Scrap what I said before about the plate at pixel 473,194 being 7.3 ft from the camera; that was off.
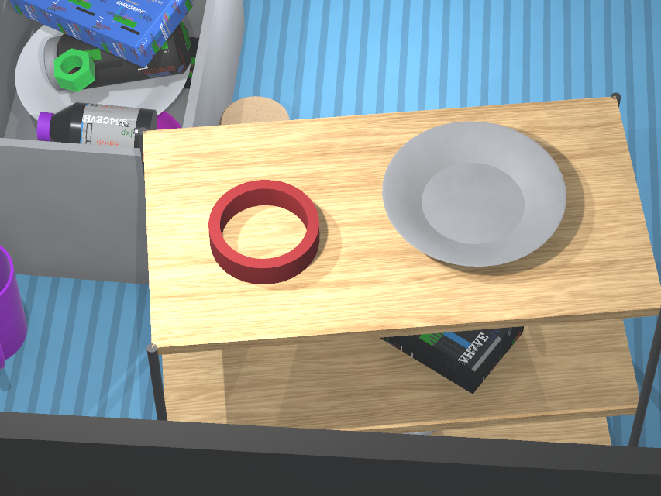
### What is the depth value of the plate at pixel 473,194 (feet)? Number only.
5.6

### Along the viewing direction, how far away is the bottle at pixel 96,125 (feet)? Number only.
6.5

